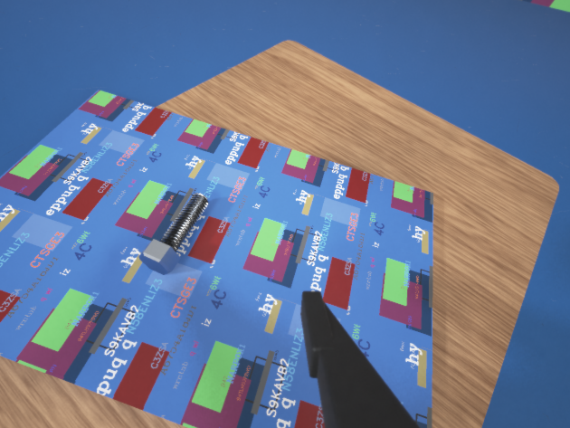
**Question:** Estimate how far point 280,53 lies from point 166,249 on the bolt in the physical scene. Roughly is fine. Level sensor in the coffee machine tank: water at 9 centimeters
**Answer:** 24 centimeters

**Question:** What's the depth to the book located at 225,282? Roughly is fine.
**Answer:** 16 centimeters

